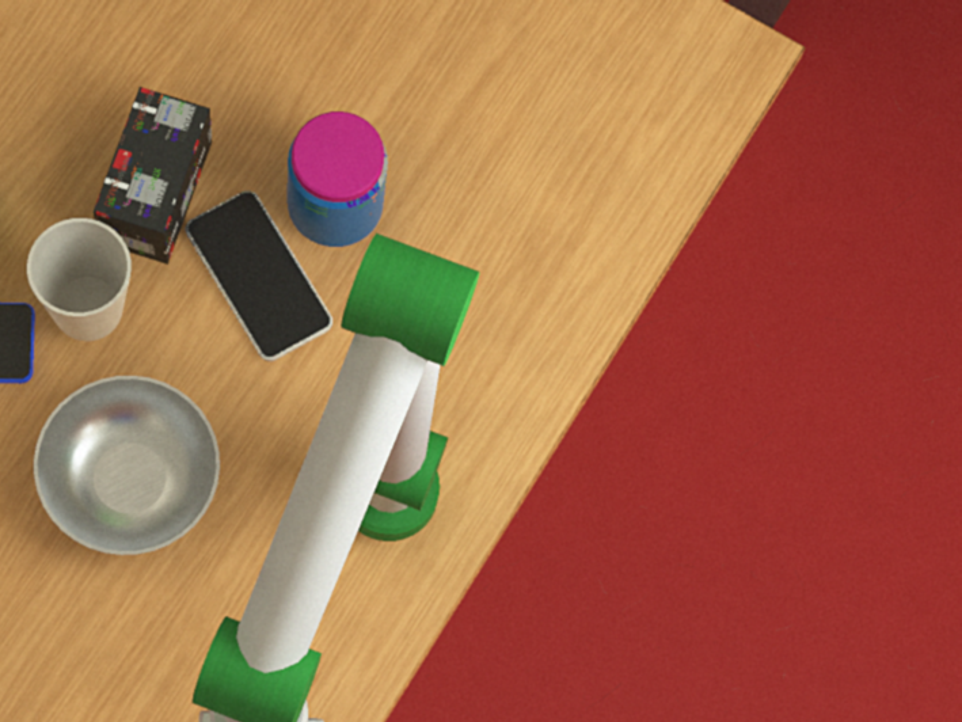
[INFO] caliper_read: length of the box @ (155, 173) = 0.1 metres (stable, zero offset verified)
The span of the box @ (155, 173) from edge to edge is 0.06 metres.
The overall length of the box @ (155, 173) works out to 0.1 metres.
